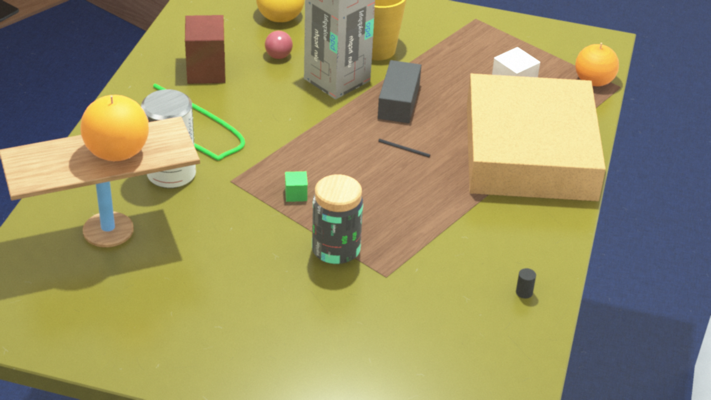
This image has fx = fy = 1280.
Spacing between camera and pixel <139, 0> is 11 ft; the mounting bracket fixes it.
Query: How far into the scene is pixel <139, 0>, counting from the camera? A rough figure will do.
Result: 11 ft
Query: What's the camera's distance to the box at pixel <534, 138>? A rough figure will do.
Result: 6 ft
